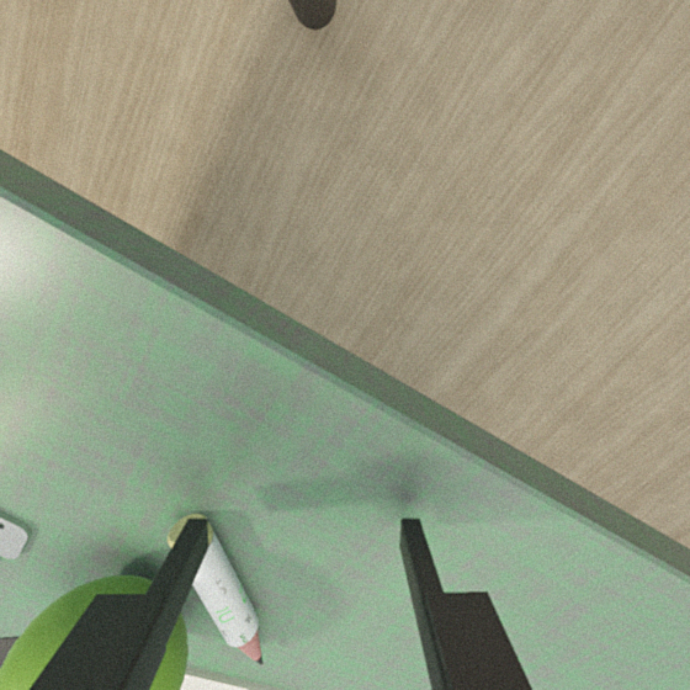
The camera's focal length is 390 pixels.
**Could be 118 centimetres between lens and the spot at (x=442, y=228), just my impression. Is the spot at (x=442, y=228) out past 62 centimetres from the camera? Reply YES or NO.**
YES

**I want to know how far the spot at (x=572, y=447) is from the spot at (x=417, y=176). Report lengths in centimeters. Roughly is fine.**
91

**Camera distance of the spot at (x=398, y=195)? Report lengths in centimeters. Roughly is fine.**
93

